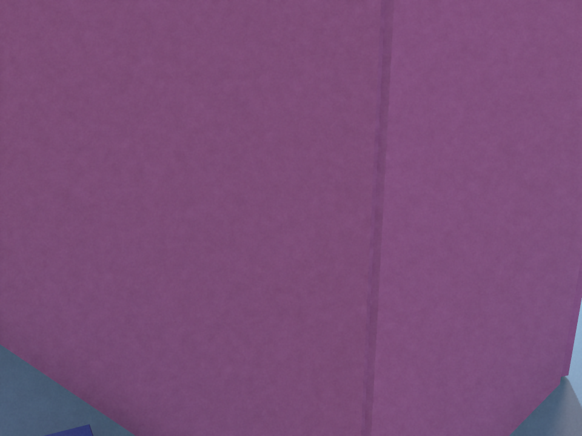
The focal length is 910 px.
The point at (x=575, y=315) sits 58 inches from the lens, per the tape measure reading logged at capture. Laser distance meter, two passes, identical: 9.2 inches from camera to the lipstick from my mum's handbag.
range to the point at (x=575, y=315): 58 inches
